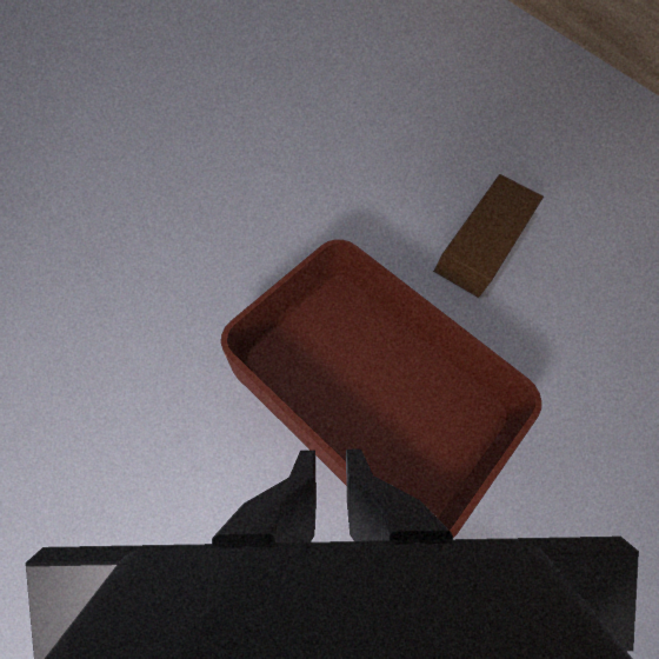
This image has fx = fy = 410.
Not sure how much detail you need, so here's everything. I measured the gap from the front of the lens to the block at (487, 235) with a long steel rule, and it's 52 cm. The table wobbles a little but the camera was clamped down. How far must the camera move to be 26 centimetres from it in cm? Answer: 26
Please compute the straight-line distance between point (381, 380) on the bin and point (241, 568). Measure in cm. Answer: 38.3
